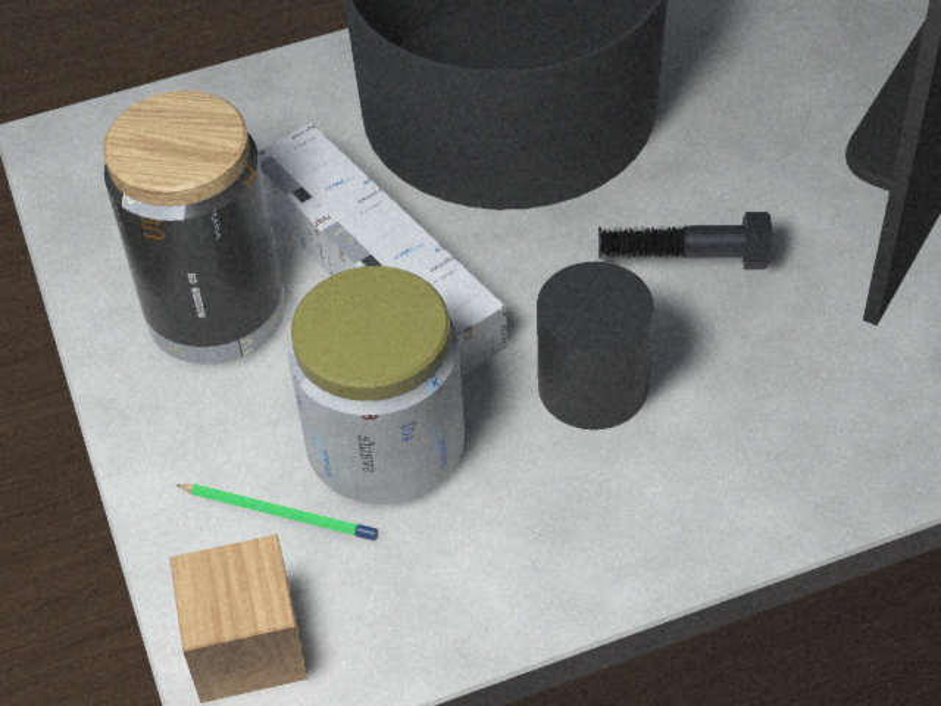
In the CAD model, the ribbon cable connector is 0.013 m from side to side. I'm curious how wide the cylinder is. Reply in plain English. The physical width of the cylinder comes out to 0.061 m.
